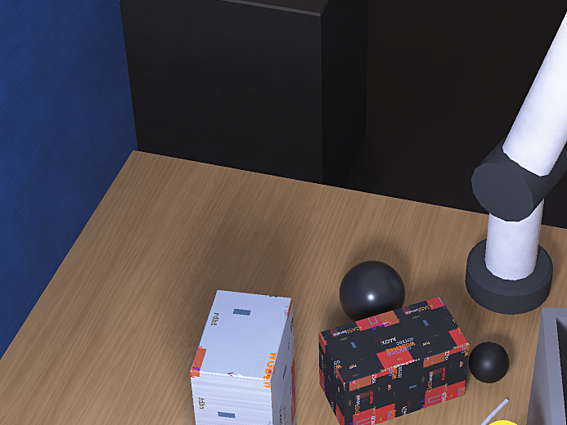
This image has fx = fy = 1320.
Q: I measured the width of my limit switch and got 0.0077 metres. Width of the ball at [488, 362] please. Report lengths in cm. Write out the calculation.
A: Depth ≈ 127.0 cm
Edges: (474, 376), (503, 348)
Apparent span = sqrt((503 - 474)^2 + (376 - 348)^2) = 40 px
Physical span = depth * apparent span / focal length = 127.0 * 40 / 1320 = 3.8 cm
